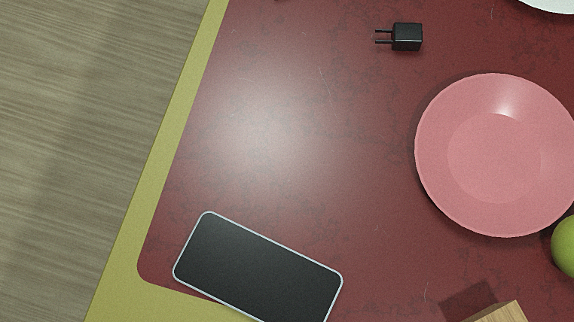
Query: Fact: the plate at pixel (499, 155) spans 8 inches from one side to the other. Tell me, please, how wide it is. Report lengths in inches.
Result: From what you told me, 8 inches.
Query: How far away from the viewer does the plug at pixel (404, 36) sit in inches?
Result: 34.5 inches from the camera.
